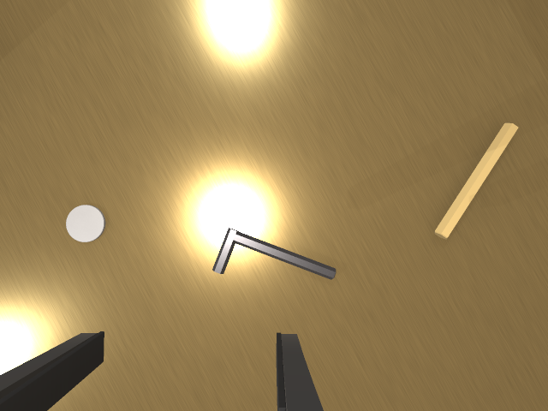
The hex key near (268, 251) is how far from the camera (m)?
0.18 metres.
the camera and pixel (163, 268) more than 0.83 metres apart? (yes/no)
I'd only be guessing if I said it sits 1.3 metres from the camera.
No.
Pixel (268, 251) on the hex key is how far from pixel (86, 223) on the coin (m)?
0.11 metres.
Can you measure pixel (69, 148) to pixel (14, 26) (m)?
0.08 metres.
